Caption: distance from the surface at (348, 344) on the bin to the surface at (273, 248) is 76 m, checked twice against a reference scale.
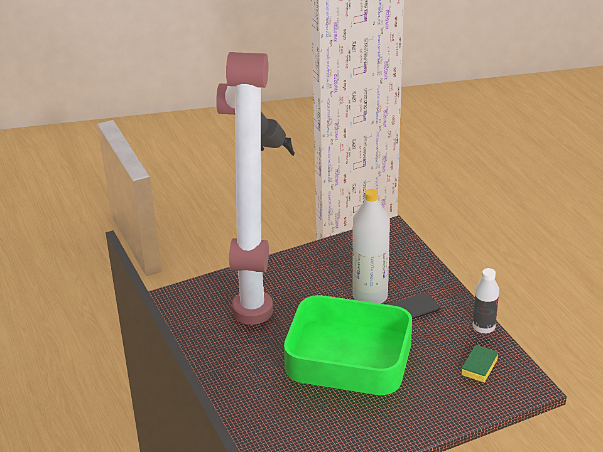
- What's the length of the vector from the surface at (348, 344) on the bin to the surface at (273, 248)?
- 76 m can't be right. It looks like about 1.71 m.
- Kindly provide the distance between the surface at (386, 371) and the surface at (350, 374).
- About 0.08 m
